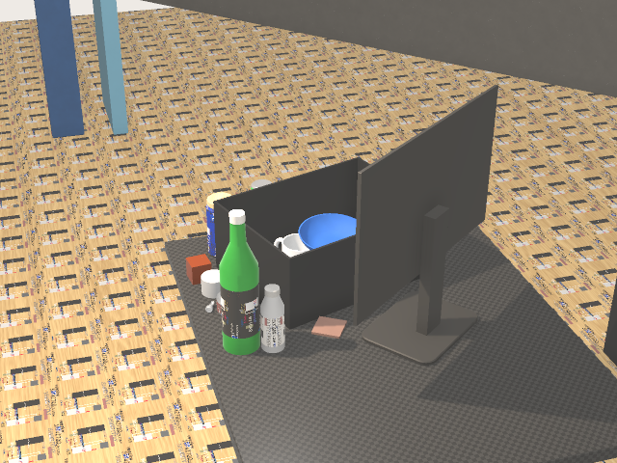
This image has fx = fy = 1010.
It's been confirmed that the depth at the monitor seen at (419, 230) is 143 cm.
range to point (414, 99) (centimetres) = 384
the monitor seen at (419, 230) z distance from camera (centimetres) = 143
